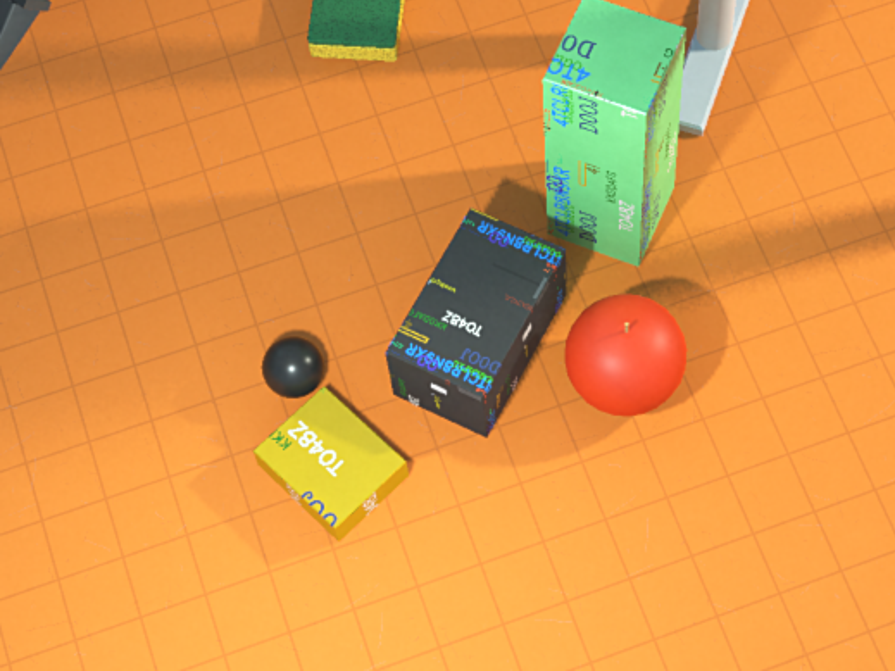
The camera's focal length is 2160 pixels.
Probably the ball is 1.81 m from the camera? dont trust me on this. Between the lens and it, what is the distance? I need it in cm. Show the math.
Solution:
Physical size ≈ 4.1 cm
Opposite edges: (262, 367), (323, 367)
Size in the image = 323 - 262 = 61 px
Depth = focal length * physical size / size in the image = 2160 * 4.1 / 61 = 145.2 cm
